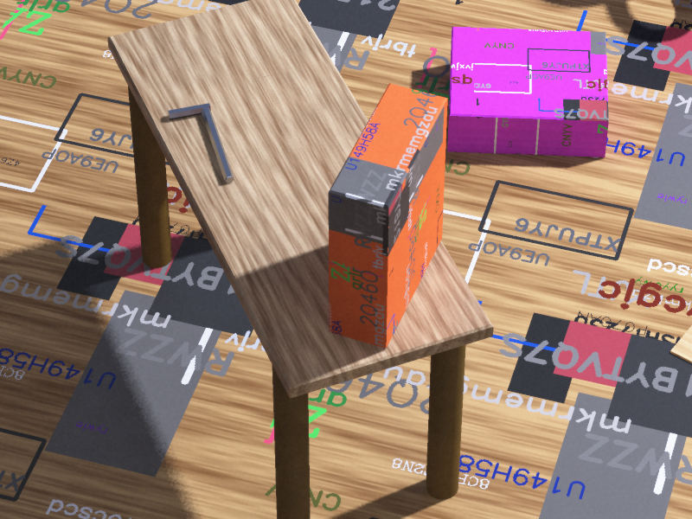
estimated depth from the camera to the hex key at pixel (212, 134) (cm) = 111.4
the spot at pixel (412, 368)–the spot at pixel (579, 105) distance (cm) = 18.1
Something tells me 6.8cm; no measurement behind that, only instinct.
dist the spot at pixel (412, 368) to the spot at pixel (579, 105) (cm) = 18.1
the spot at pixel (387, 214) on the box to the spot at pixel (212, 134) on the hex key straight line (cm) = 16.4
